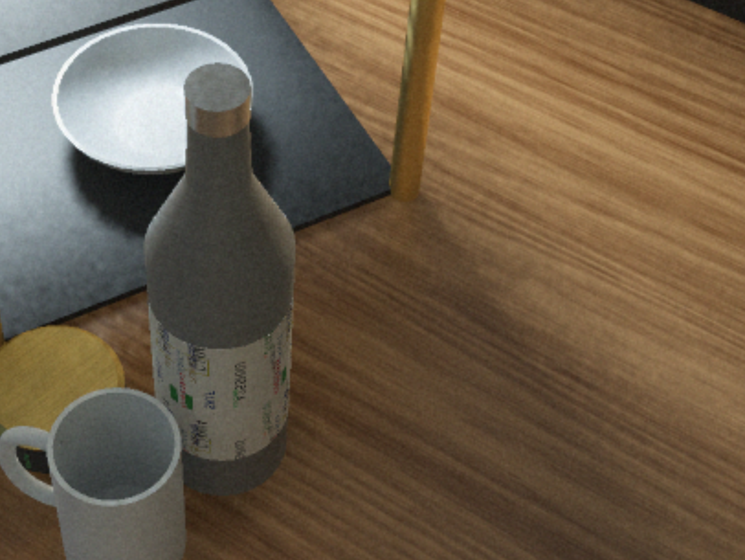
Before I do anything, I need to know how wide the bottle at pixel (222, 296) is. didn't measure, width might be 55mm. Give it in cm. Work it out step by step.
Depth ≈ 75.5 cm
Edges: (147, 279), (292, 279)
Apparent span = 292 − 147 = 145 px
Focal length ≈ 1540 px
True span = depth × apparent span ÷ focal length = 75.5 × 145 ÷ 1540 = 7.1 cm
